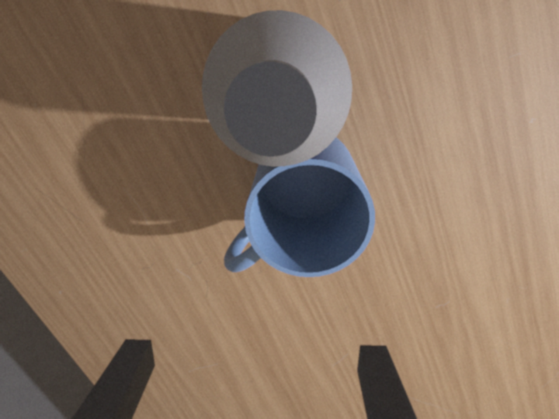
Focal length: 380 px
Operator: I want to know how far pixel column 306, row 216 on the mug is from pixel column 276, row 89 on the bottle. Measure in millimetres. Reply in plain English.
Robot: It's about 179 millimetres.
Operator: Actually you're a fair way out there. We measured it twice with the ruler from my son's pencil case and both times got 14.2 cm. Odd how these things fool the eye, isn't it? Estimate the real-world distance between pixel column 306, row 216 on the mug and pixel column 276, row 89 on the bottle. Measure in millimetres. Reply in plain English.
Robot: Using the given value, 142 millimetres.
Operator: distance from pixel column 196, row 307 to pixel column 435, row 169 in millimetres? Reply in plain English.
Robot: 180 millimetres
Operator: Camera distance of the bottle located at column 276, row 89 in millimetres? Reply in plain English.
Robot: The camera is 95 millimetres from the bottle located at column 276, row 89.
